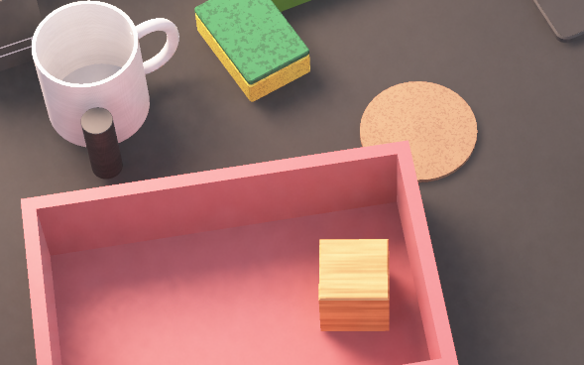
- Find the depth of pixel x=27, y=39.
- Roughly 5.3 feet
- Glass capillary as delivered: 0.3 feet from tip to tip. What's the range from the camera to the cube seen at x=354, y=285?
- Roughly 4.8 feet
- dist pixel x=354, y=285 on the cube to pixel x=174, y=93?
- Roughly 0.9 feet
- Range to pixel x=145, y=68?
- Roughly 5.3 feet
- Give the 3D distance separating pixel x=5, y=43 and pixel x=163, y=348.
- Roughly 1 foot
